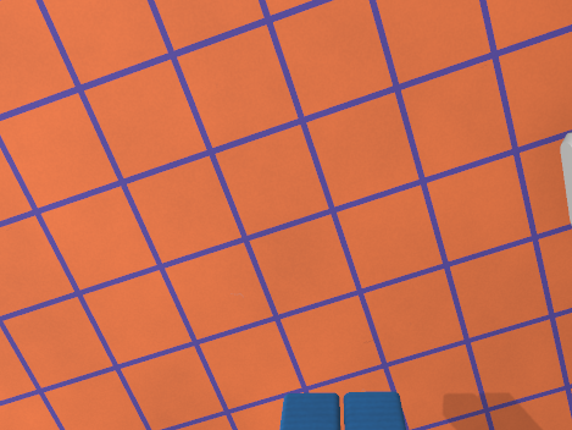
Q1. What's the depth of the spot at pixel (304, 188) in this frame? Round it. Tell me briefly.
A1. It's roughly 19 cm from the lens.

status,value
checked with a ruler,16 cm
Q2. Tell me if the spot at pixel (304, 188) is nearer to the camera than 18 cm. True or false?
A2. True.

